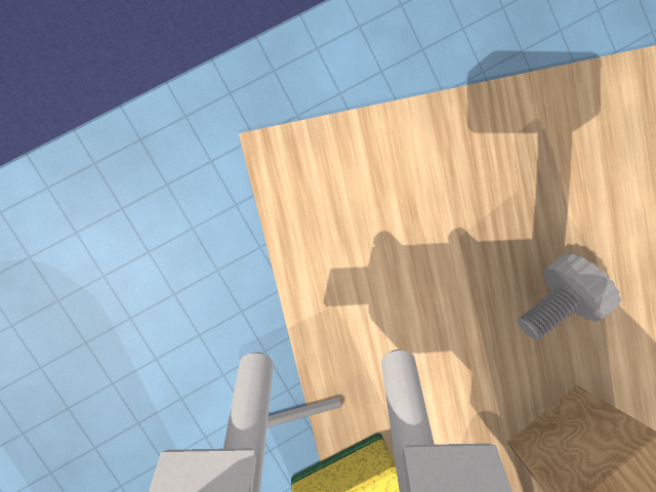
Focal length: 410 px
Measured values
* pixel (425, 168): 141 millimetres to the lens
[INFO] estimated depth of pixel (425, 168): 141 millimetres
